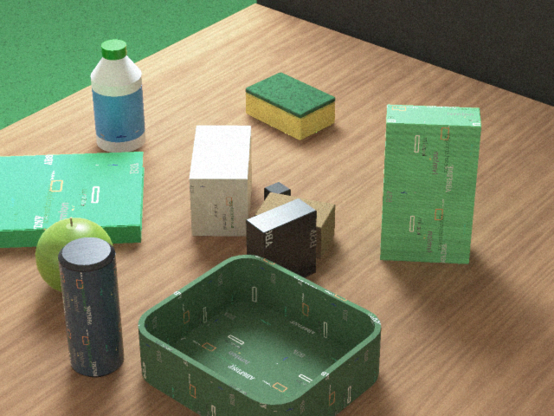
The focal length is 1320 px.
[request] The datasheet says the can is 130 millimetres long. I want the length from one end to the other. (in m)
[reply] 0.13 m
